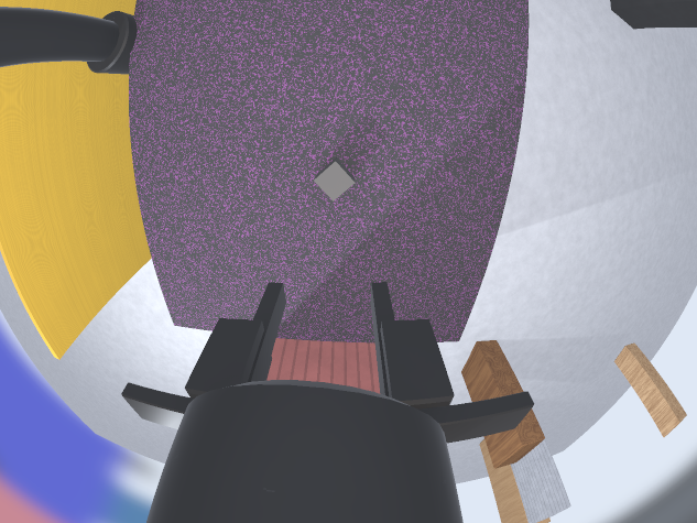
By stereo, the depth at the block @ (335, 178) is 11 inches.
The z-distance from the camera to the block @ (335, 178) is 11 inches.
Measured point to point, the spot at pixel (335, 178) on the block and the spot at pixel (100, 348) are 98.9 inches apart.
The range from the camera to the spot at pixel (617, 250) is 46 inches.
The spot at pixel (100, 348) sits 60.7 inches from the camera.
